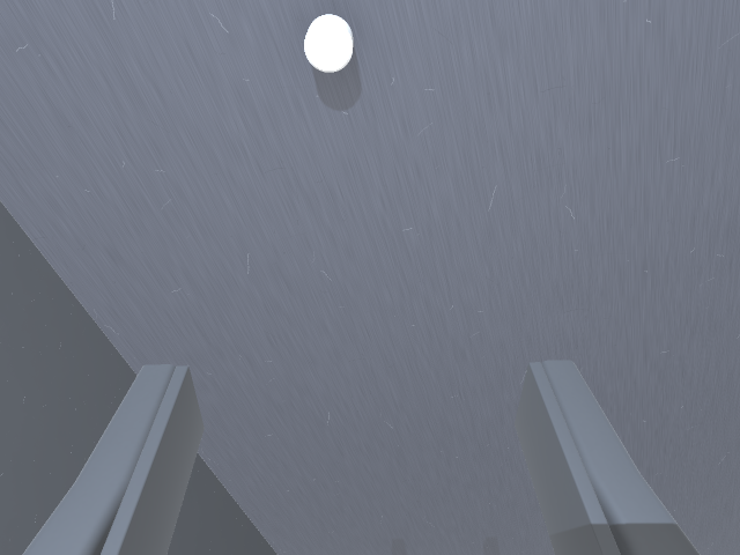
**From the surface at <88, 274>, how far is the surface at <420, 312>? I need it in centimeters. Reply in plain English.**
Somewhere around 26.1 cm.

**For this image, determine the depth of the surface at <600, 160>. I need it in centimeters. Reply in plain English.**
36.3 cm or so.

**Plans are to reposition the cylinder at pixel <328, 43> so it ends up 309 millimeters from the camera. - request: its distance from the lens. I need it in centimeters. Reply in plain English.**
Close to 29.6 cm.

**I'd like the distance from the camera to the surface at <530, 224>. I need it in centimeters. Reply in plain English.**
It's 39.1 cm away.

